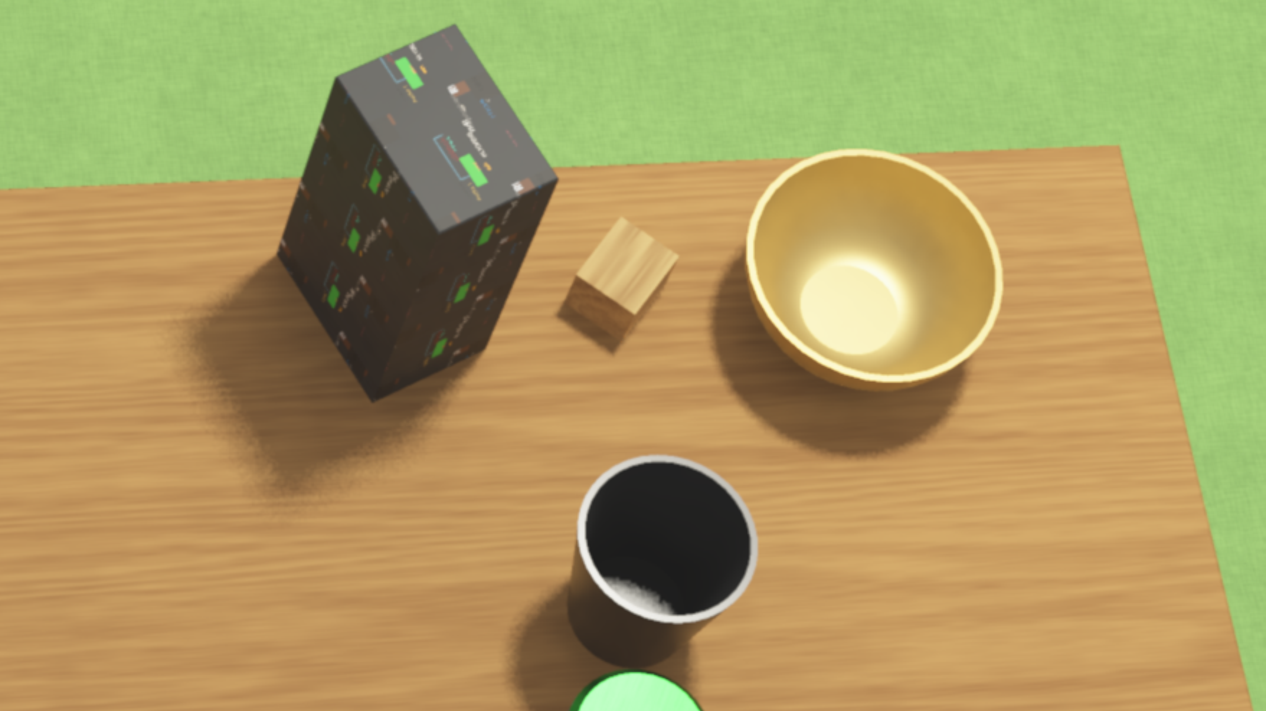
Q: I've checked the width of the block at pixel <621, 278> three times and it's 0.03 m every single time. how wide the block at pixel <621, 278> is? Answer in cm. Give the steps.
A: Actual size: about 3.0 cm (your figure)
So the width is 3.0 cm.
